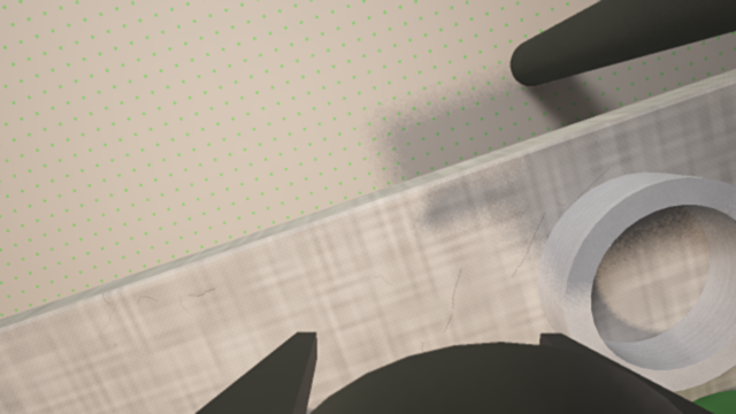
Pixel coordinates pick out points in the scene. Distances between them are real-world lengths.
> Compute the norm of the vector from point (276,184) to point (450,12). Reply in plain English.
I get 0.483 metres.
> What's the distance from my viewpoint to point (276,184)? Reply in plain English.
It's 0.801 metres away.
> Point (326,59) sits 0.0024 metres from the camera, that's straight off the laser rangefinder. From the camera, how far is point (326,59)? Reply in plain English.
It looks closer to 0.764 metres, so I'd double-check that 0.0024 metres.
